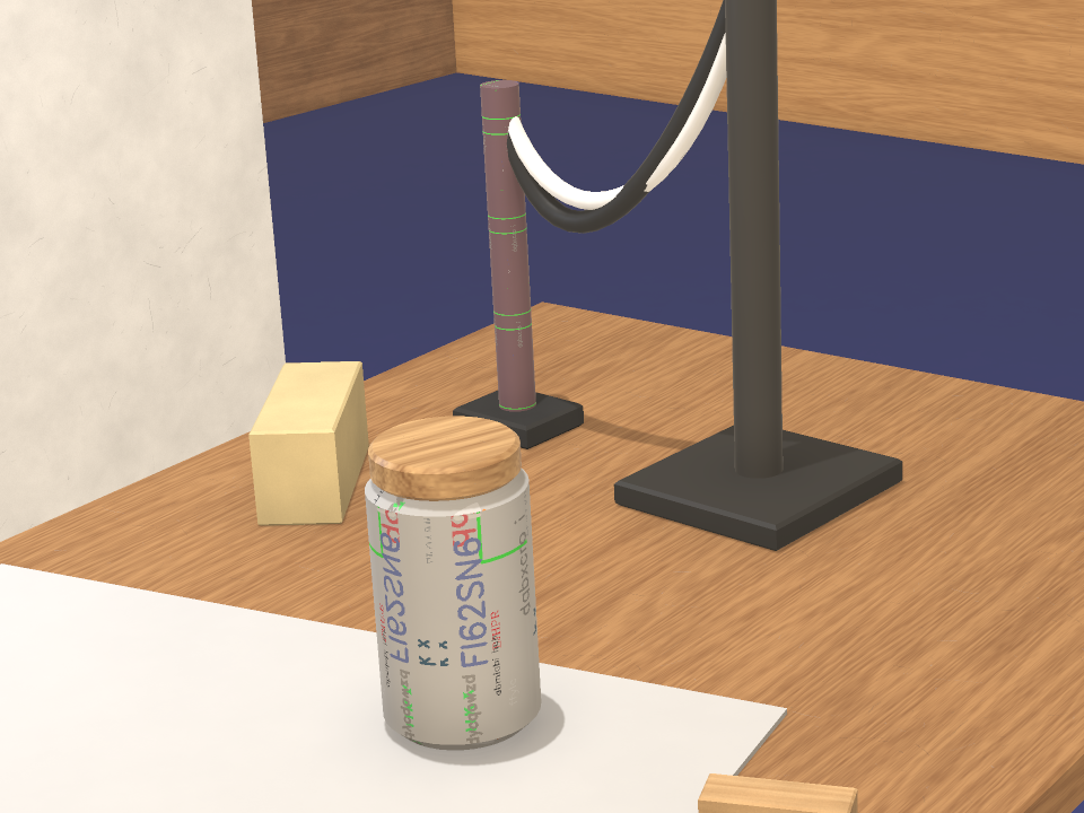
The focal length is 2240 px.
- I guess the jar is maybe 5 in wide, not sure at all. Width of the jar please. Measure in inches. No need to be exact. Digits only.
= 3
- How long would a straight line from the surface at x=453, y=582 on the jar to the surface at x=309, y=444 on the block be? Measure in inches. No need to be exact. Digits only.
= 11
